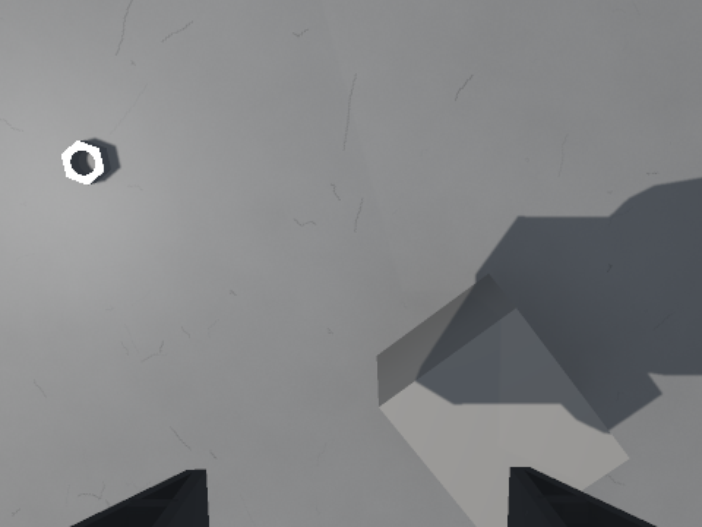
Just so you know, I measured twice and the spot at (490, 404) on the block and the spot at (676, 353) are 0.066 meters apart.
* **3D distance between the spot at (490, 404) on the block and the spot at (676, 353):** 0.066 meters
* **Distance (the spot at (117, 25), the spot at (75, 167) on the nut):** 0.037 meters
